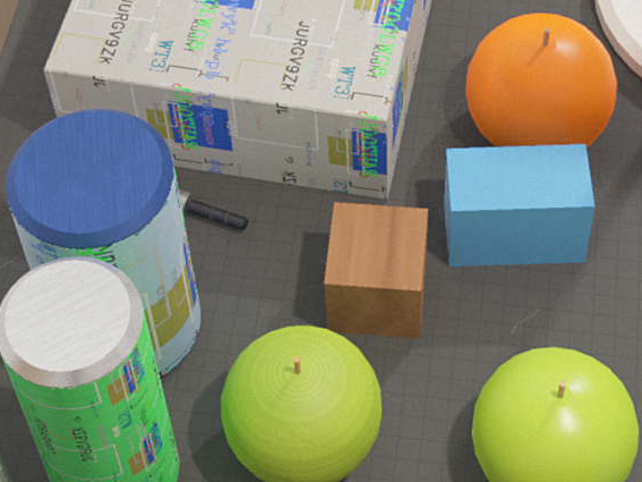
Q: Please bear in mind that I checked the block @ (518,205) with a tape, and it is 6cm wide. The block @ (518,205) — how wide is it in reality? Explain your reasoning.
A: Real span = 6.0 cm (as stated)
So the width is 6.0 cm.
